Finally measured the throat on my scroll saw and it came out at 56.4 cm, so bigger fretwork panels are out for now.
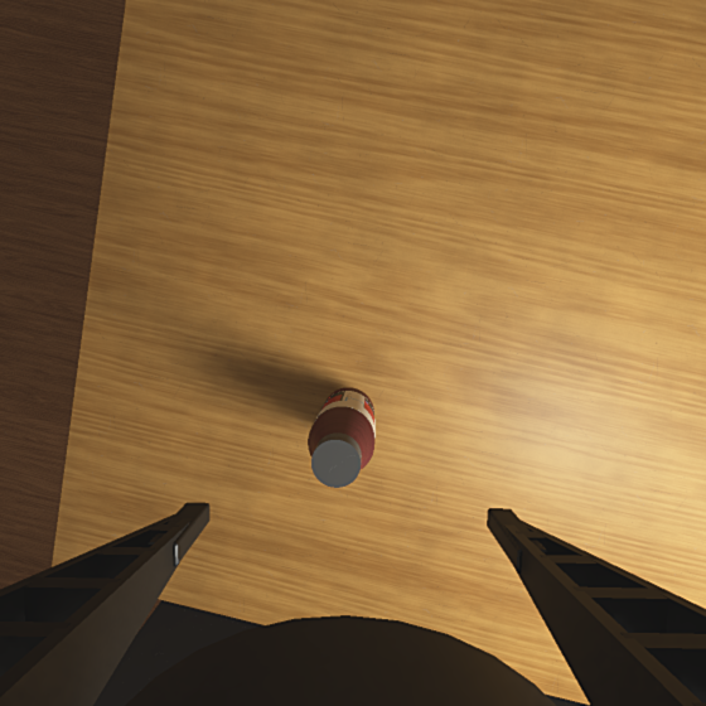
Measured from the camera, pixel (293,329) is 33.9 cm away.
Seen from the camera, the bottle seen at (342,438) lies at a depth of 23.1 cm.
